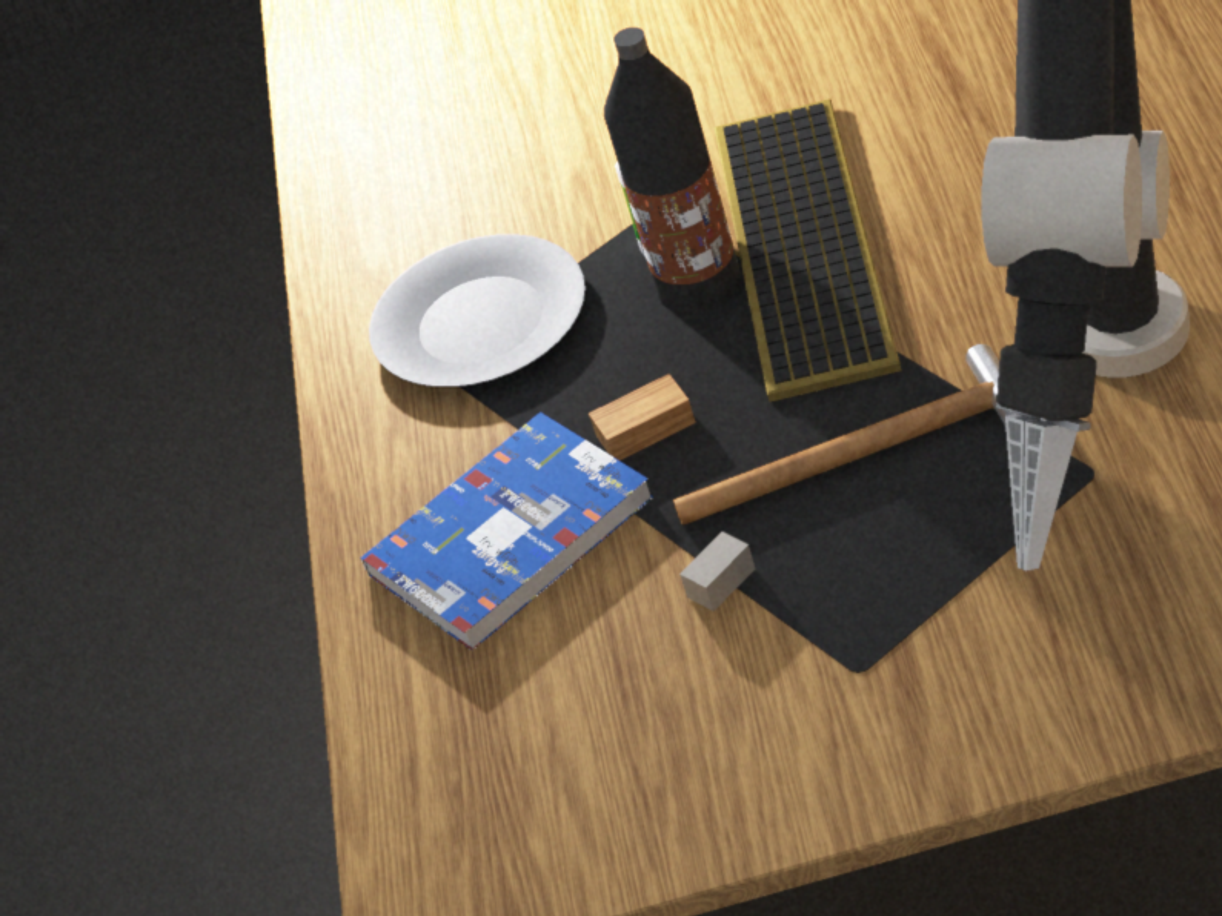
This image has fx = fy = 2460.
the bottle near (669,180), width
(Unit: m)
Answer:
0.09
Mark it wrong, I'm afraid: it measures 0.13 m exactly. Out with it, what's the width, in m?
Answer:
0.13
